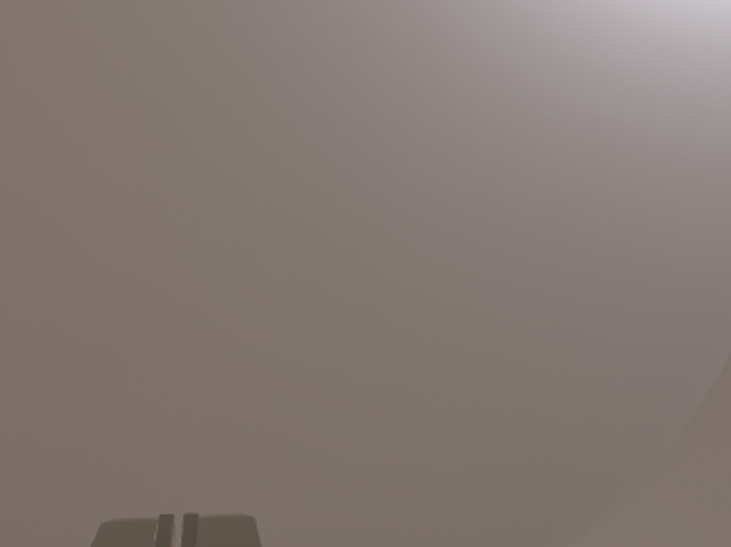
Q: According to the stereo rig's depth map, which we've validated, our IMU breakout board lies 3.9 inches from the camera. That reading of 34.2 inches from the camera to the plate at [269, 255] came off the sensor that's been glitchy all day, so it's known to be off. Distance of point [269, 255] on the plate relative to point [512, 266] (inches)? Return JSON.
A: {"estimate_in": 1.4}
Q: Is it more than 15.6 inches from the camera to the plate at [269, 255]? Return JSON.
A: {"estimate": false}
